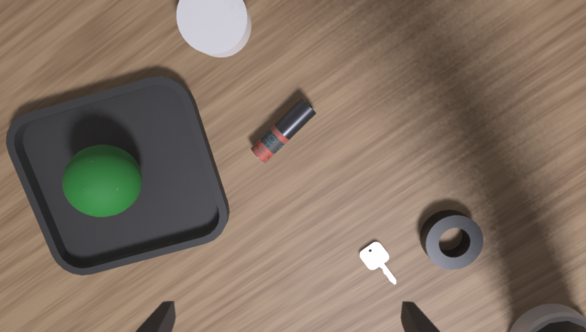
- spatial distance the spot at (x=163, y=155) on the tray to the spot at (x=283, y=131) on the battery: 5 inches
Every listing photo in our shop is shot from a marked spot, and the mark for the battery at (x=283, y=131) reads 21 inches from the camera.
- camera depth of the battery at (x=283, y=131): 21 inches
